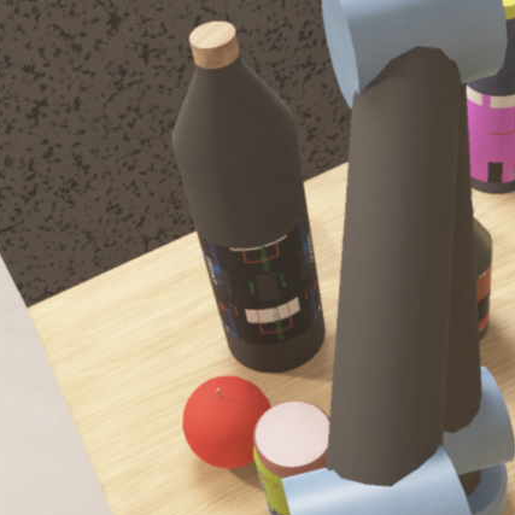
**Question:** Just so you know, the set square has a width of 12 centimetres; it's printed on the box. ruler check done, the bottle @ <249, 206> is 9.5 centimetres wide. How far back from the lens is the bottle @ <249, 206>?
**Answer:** ~71.8 centimetres.

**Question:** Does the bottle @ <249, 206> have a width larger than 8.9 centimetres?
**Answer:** Yes.

